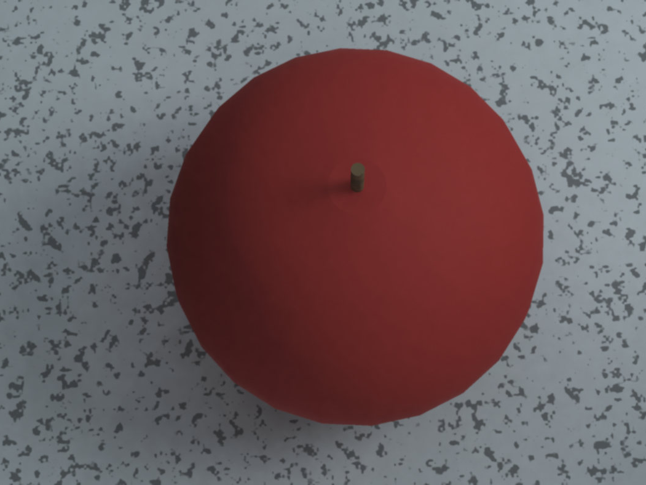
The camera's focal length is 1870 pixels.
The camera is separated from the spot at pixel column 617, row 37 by 43.2 cm.
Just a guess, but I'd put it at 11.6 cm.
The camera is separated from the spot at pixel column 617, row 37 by 43.2 cm.
